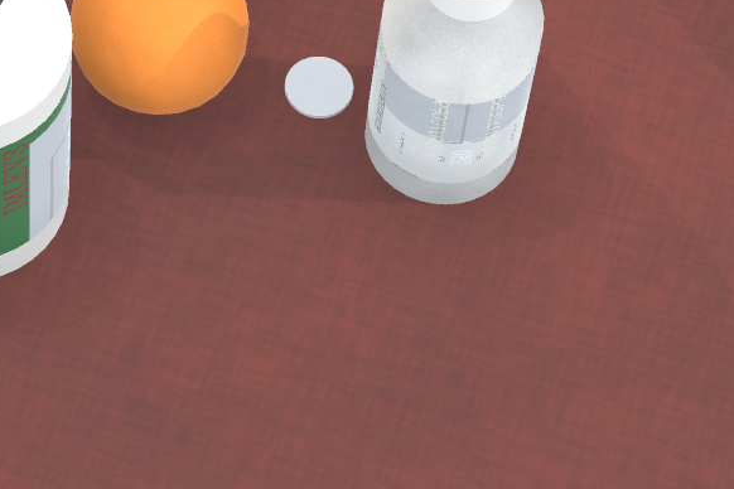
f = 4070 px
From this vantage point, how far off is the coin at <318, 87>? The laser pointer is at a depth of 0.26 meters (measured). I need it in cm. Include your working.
True size ≈ 2.3 cm
Edge pixels: (285, 87), (352, 87)
Apparent size = 352 - 285 = 67 px
Depth = focal length * true size / apparent size = 4070 * 2.3 / 67 = 139.7 cm
